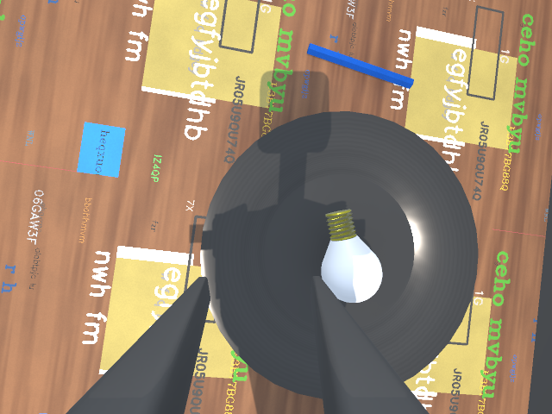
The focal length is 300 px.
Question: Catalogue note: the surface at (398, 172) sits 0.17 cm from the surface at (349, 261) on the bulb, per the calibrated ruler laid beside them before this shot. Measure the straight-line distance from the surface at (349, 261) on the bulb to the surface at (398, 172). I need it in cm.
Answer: I think there's been a mix-up: it looks like 7.8 cm, not 0.17 cm.

